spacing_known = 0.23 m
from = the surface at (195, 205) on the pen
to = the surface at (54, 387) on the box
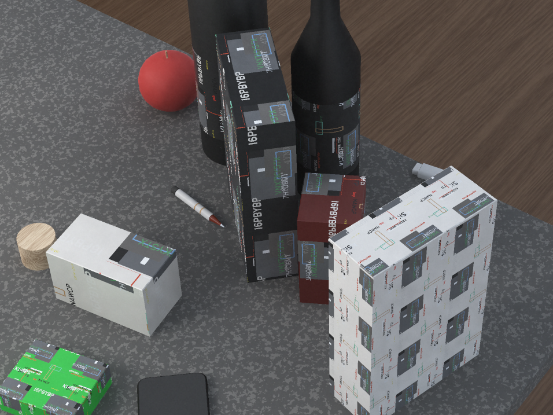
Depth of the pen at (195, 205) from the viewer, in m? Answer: 1.11 m from the camera.
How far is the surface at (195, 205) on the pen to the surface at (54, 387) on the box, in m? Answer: Straight line: 0.23 m.
